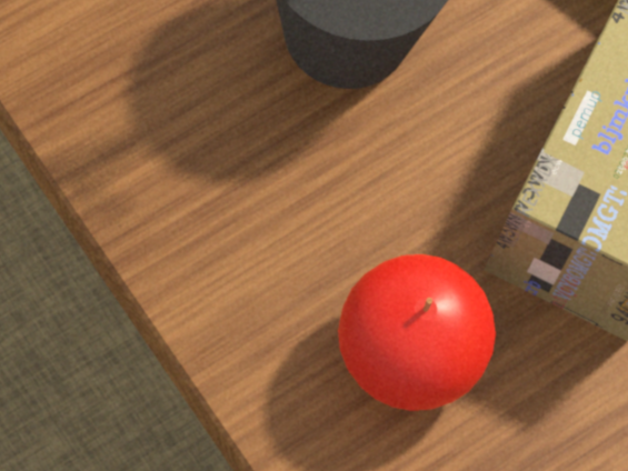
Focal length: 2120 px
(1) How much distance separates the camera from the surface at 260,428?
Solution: Roughly 890 millimeters from the viewpoint.
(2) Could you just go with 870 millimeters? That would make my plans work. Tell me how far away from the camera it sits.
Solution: 890 millimeters from the camera.
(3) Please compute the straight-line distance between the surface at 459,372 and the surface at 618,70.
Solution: roughly 144 millimeters
